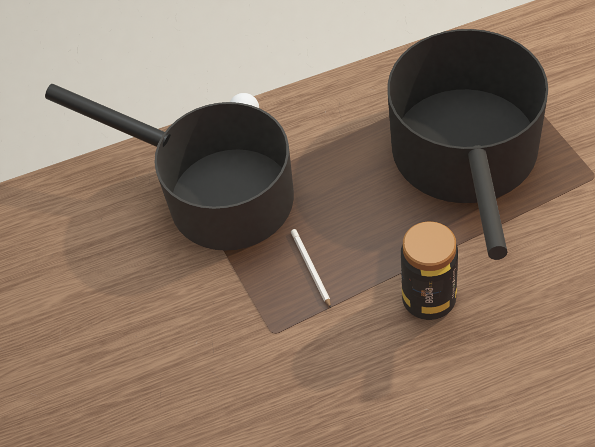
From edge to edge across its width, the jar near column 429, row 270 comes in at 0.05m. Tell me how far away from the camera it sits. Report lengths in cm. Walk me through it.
Real size ≈ 5.0 cm, as given
Edge pixels: (401, 270), (457, 270)
Apparent size = 457 - 401 = 56 px
Focal length ≈ 1170 px
Distance from the camera = focal length · real size / apparent size = 1170 · 5.0 / 56 = 104.5 cm
